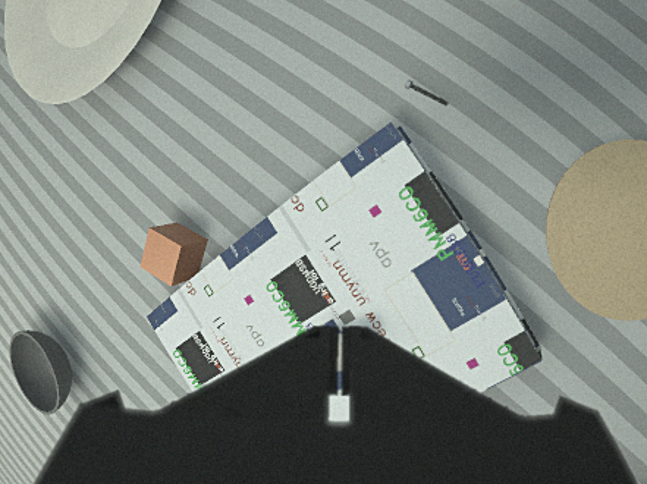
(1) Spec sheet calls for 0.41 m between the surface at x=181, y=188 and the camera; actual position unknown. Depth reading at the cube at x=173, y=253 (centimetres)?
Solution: In camera coordinates, the cube at x=173, y=253 has a depth of 29.6 cm.
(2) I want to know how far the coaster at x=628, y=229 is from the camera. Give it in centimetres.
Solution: Relative to the camera, the coaster at x=628, y=229 sits at a depth of 21.5 cm.
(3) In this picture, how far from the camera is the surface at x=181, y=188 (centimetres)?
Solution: Relative to the camera, the surface at x=181, y=188 sits at a depth of 32.3 cm.
